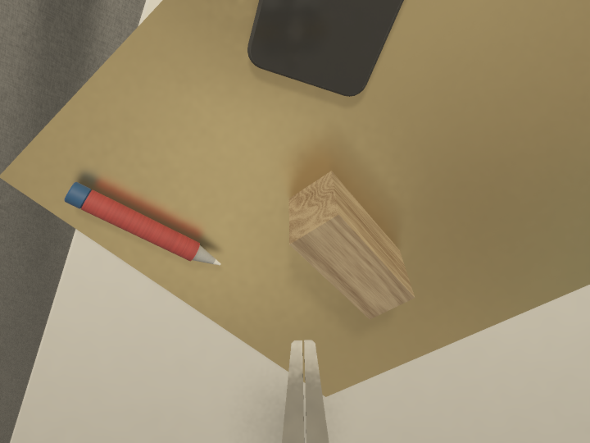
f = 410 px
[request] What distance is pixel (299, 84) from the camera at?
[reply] 253 mm
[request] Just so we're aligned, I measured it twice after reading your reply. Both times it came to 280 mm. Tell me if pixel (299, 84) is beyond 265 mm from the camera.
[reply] Yes
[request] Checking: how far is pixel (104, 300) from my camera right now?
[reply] 414 mm
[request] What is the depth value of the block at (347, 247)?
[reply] 296 mm
